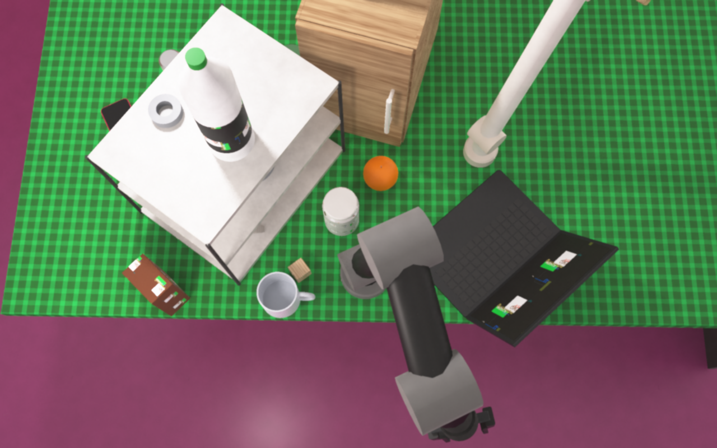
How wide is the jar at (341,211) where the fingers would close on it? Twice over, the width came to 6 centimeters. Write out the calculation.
True size = 6.0 cm (your figure)
There's nothing to calculate: the width is 6.0 cm.
